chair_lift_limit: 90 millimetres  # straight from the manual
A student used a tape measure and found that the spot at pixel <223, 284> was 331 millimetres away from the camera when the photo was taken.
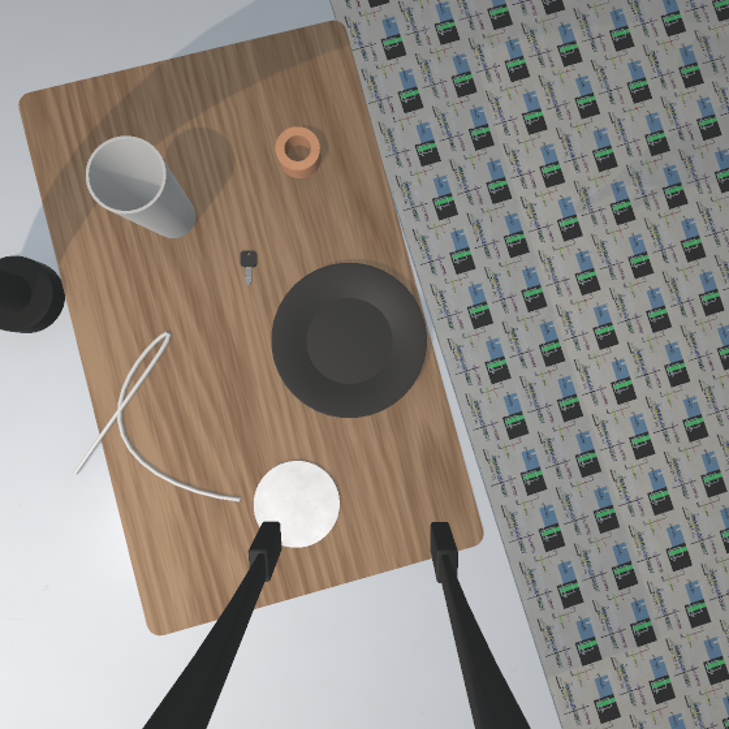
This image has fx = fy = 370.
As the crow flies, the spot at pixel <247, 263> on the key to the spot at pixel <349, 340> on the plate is 113 millimetres.
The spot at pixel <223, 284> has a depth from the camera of 331 millimetres.
